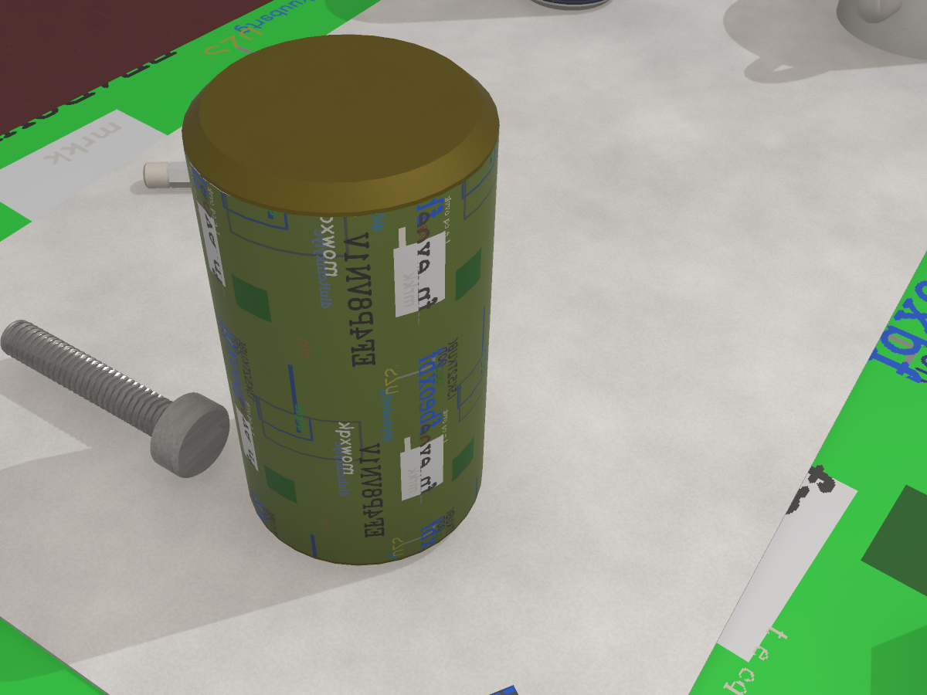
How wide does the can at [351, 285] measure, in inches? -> Around 2.5 in
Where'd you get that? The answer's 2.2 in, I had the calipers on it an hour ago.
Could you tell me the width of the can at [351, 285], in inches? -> 2.2 in
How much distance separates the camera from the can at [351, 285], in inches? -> Around 7.5 in
